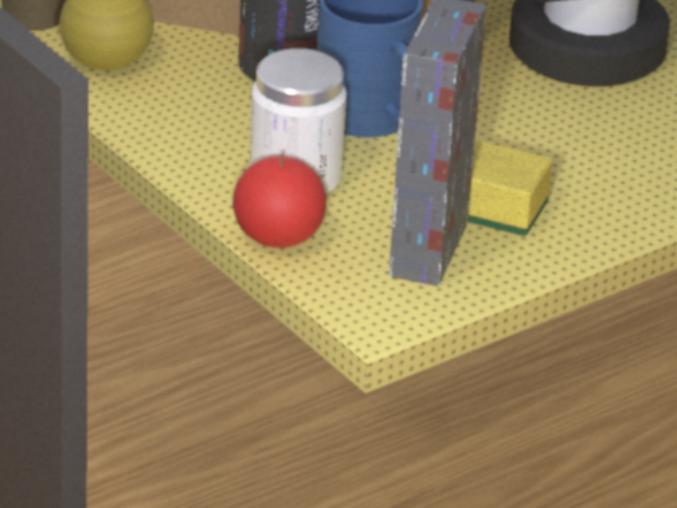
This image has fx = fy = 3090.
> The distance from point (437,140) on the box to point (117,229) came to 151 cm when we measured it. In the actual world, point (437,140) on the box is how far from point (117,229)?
151 cm
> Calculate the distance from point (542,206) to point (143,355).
Approximately 118 cm
